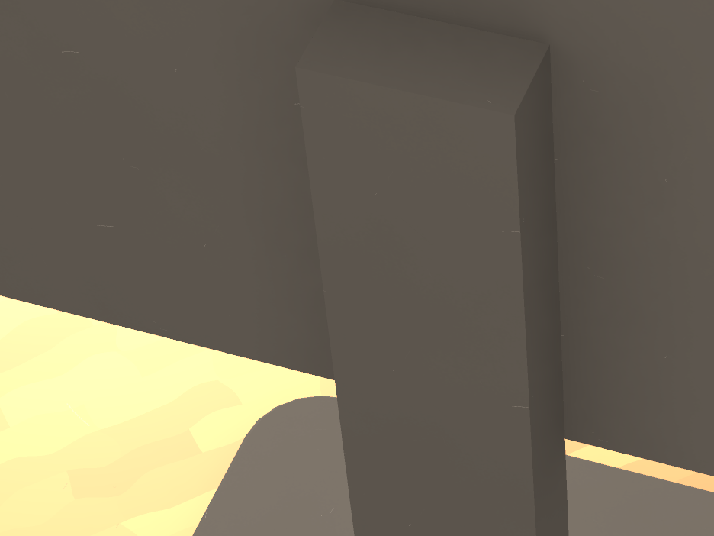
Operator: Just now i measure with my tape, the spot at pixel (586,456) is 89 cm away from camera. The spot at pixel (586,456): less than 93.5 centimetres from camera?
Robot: yes
